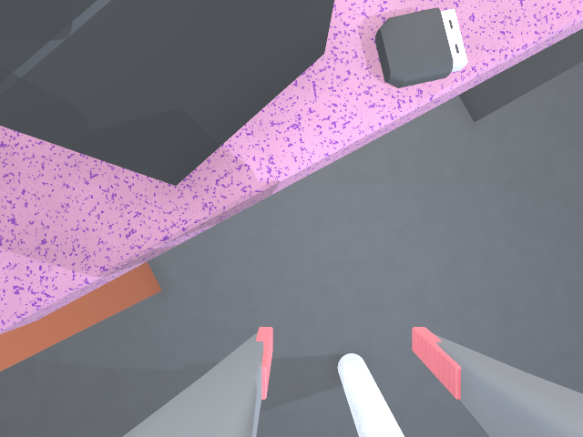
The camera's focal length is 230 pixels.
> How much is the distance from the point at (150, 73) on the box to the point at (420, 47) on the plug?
0.126 meters.
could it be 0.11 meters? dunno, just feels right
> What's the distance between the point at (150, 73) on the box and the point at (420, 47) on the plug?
0.126 meters.
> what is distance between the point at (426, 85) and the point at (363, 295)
0.707 meters.
